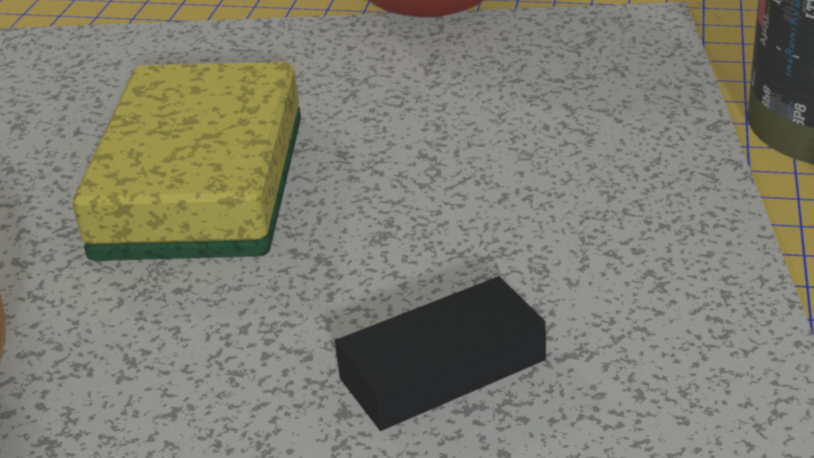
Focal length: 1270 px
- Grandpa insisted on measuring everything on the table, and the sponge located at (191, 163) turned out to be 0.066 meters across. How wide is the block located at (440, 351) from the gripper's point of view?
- ~0.029 meters
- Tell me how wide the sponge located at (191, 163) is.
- 0.066 meters
